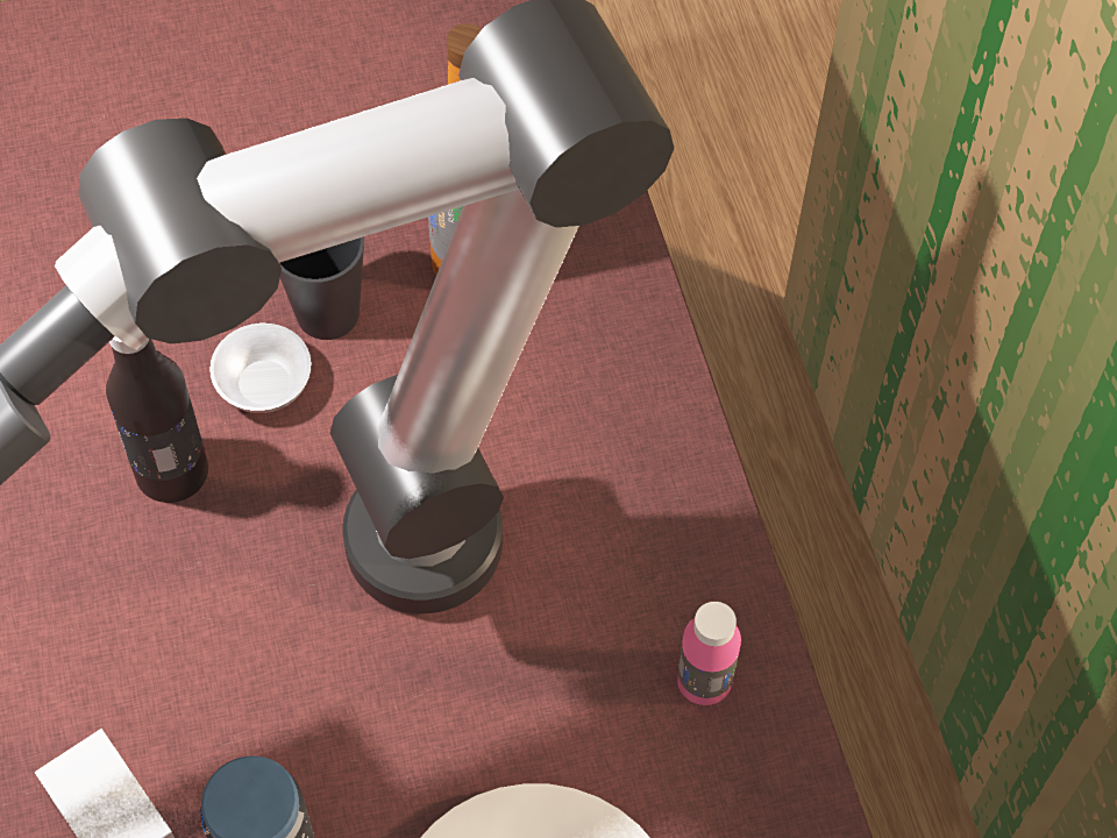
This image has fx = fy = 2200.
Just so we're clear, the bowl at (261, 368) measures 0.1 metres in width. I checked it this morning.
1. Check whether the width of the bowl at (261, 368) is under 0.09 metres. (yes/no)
No
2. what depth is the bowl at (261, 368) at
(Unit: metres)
2.26 metres
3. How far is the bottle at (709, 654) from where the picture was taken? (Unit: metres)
2 metres
